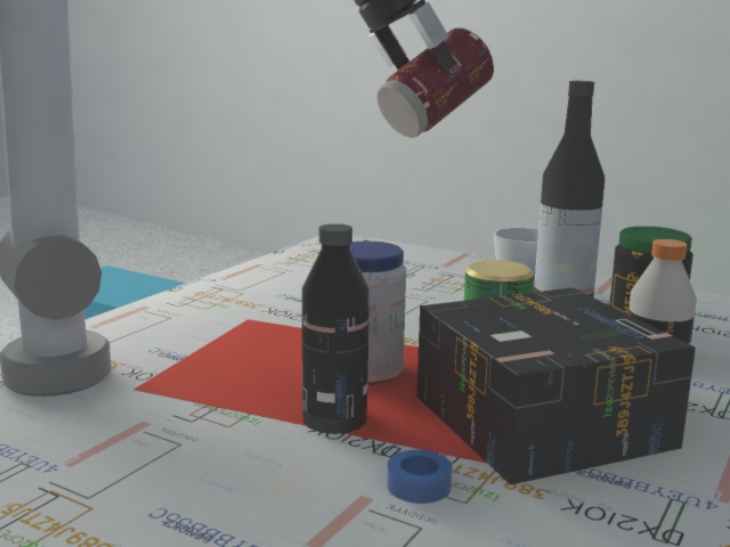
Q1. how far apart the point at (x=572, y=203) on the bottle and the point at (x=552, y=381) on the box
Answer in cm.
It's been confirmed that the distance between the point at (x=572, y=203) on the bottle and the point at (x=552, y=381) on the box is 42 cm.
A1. 42

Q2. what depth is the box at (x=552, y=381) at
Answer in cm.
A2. 72.7

